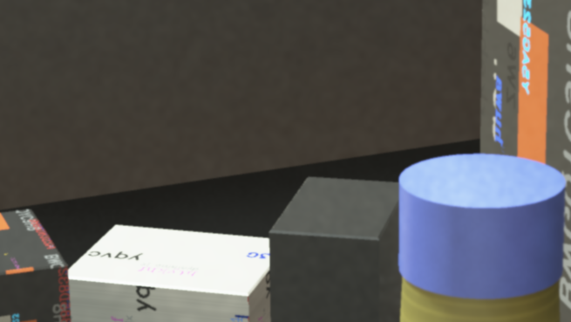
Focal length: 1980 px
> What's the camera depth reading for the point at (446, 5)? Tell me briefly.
Somewhere near 1222 millimetres.
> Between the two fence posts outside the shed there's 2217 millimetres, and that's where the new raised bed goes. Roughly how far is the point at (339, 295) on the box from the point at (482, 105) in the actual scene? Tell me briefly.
Somewhere around 221 millimetres.
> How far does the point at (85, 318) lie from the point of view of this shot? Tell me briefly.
Its depth is about 868 millimetres.
